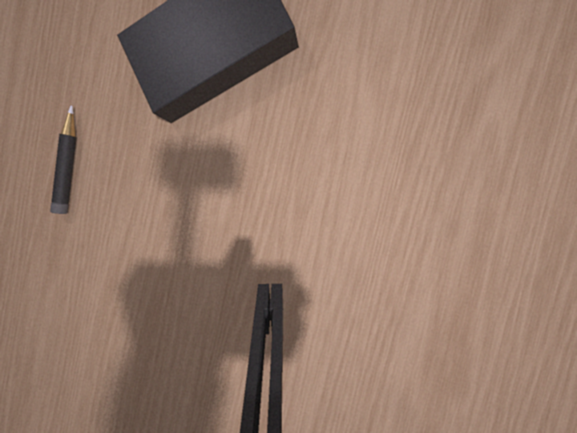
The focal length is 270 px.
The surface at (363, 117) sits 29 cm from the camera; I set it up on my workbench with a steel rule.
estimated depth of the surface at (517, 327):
26.8 cm.
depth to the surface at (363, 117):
29 cm.
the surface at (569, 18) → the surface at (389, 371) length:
38.6 cm.
